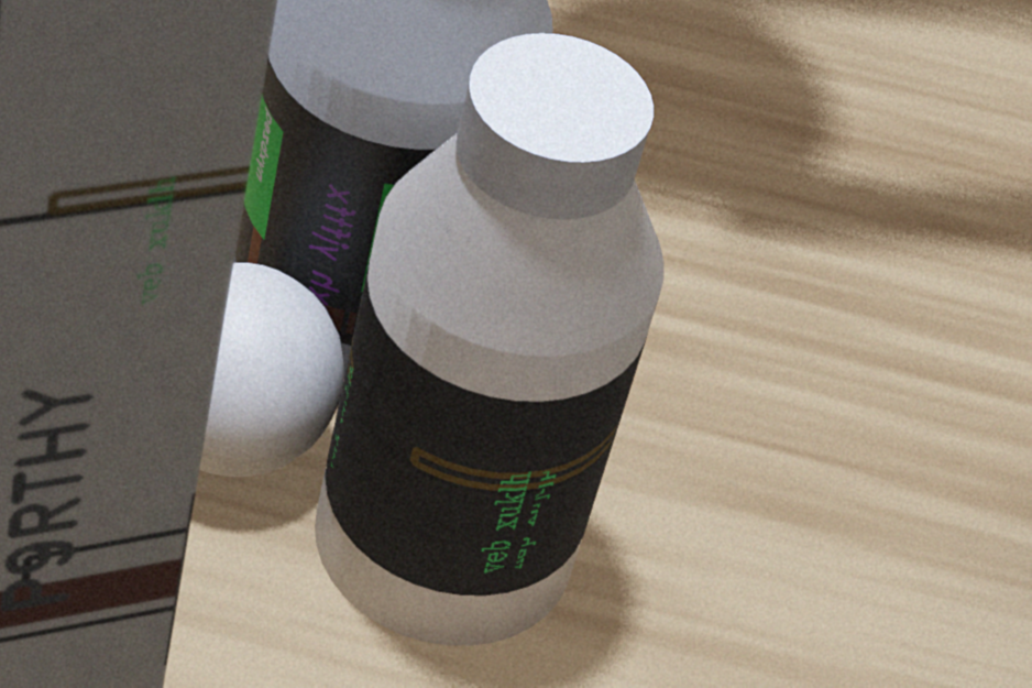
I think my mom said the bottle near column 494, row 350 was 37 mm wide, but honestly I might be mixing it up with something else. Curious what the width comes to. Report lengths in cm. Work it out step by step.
Distance from the camera: about 48.6 cm
Opposite edges: (361, 298), (633, 380)
Apparent size = sqrt((633 - 361)^2 + (380 - 298)^2) = 284 px
Focal length: about 2860 px
Actual size = distance from the camera * apparent size / focal length = 48.6 * 284 / 2860 = 4.8 cm
